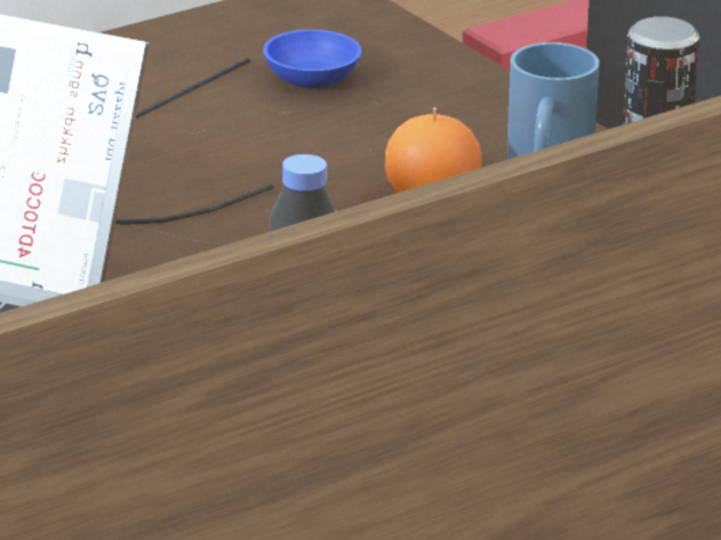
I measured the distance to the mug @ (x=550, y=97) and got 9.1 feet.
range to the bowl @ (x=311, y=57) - 10 feet
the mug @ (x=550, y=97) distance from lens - 9.1 feet
